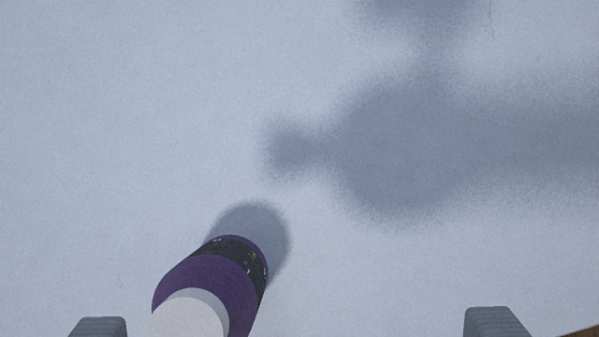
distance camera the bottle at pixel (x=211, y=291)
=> 18.7 cm
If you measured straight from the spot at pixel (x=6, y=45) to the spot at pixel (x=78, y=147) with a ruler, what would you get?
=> 7.6 cm
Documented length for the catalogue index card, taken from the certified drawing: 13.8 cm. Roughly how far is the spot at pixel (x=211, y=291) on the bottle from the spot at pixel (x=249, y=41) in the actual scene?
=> 15.4 cm
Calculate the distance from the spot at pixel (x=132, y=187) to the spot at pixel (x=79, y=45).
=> 9.2 cm
